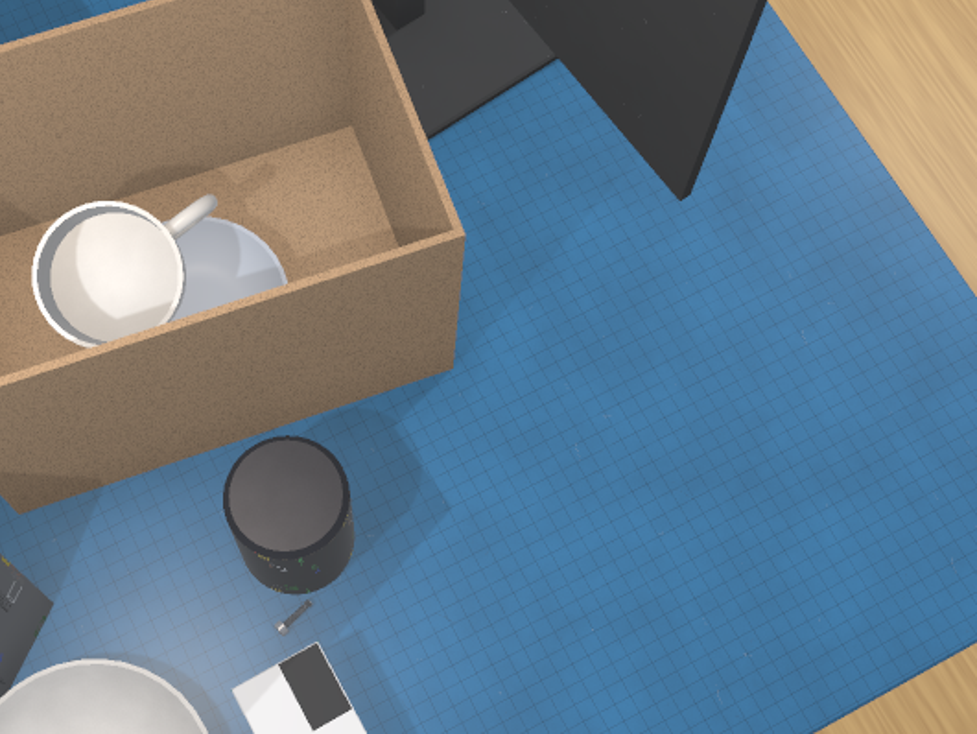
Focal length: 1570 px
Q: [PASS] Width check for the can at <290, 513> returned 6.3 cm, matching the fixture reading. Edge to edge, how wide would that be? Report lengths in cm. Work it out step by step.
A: Real size = 6.3 cm (from the question)
Answer: 6.3 cm
